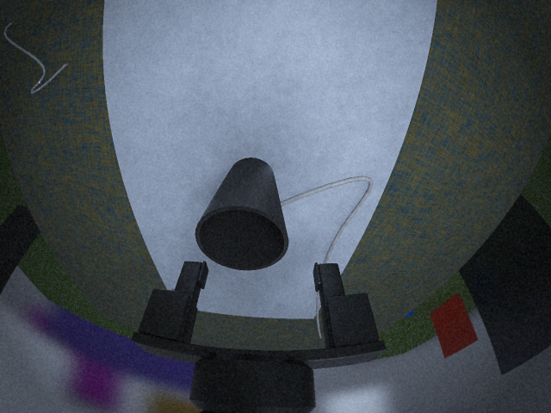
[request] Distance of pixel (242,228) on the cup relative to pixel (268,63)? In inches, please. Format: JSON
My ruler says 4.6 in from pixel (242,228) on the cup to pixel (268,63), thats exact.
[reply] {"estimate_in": 4.6}
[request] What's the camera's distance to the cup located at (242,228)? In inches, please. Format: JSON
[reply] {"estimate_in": 6.2}
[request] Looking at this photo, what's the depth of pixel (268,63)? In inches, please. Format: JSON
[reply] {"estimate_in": 4.7}
